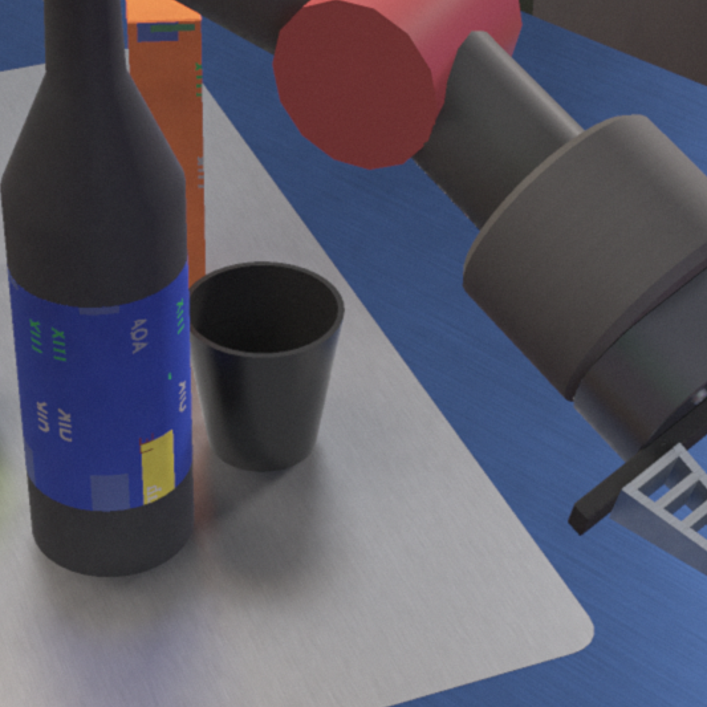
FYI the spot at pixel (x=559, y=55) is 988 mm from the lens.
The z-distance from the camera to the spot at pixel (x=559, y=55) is 988 mm.
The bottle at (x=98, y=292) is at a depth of 608 mm.
